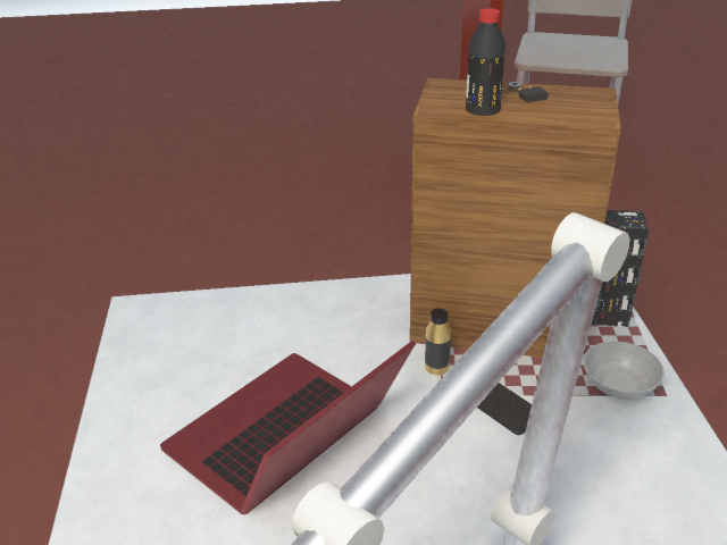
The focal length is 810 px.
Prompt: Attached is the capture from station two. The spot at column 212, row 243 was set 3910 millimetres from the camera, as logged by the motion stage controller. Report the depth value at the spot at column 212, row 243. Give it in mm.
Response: 3910 millimetres

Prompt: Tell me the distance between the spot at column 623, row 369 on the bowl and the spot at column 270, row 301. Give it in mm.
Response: 898 millimetres

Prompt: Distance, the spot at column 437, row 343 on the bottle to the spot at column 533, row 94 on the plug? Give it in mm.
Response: 580 millimetres

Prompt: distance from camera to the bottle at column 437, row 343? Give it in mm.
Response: 1829 millimetres

